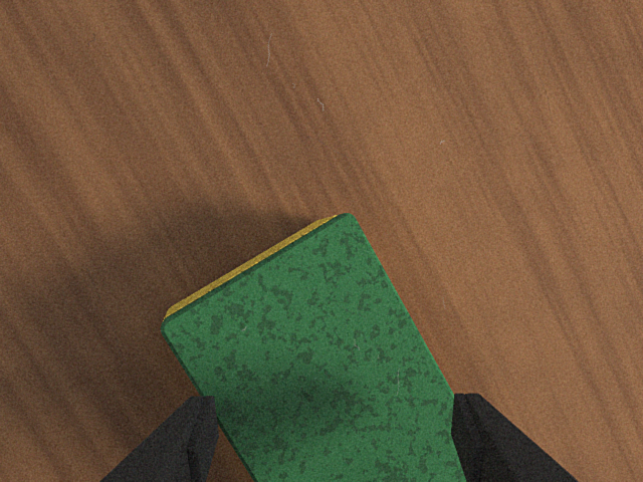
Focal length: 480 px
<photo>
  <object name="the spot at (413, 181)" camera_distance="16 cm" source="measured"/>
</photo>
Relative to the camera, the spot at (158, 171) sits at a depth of 14 cm.
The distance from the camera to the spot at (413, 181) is 16 cm.
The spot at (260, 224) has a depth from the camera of 15 cm.
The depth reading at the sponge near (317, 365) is 12 cm.
